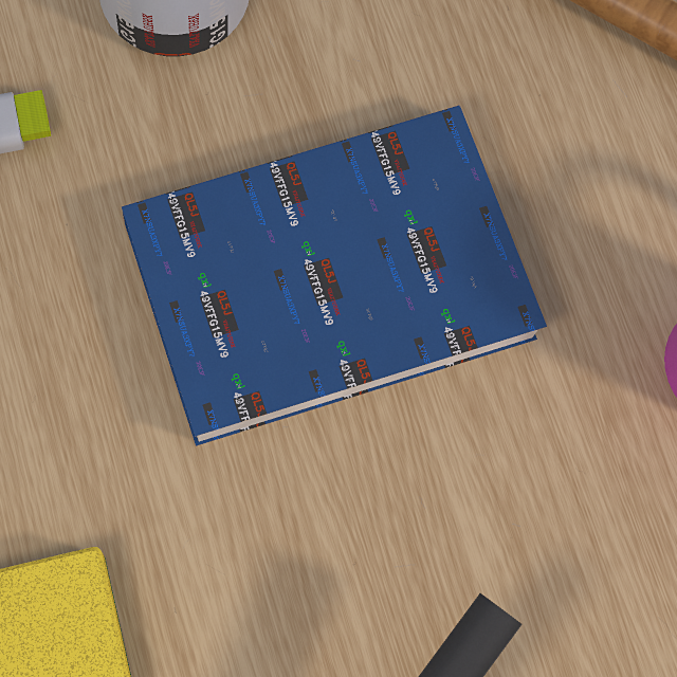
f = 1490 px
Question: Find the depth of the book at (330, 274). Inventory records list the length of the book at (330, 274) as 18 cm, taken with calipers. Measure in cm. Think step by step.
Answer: Actual size ≈ 18.0 cm (as stated)
Edges: (157, 326), (504, 218)
Size in pixels = sqrt((504 - 157)^2 + (326 - 218)^2) = 363 px
Distance from the camera = focal length * actual size / size in pixels = 1490 * 18.0 / 363 = 73.9 cm
